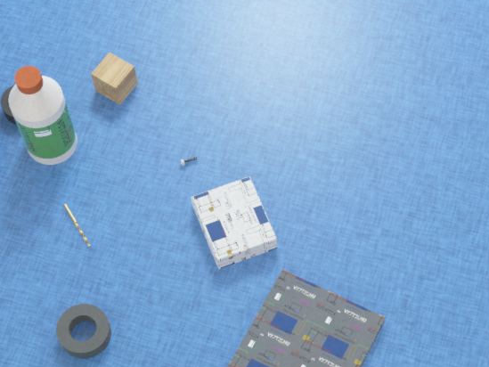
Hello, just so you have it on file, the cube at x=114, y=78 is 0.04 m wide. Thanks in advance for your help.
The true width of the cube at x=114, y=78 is 0.04 m.
